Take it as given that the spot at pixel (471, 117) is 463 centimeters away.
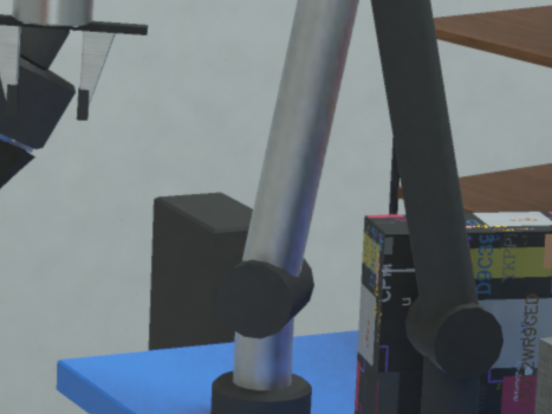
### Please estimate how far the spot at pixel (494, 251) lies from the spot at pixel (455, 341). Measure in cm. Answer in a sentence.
I get 9 centimeters.

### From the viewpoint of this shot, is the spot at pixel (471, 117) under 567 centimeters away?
yes

